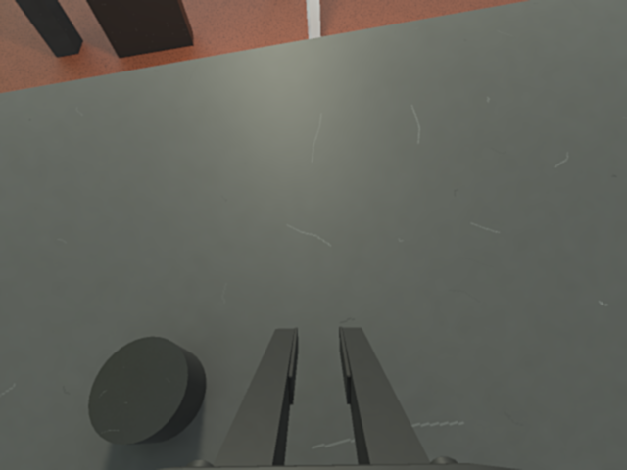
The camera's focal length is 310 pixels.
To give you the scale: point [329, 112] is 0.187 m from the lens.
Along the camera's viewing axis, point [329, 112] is 0.187 m out.
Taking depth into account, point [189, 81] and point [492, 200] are 0.203 m apart.
